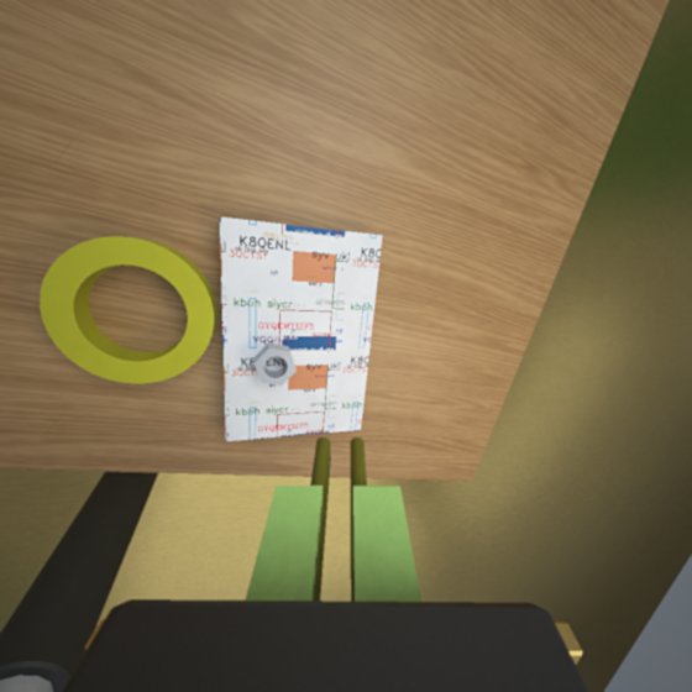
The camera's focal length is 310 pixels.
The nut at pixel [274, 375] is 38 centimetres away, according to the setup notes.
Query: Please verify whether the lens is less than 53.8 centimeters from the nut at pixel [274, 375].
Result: yep
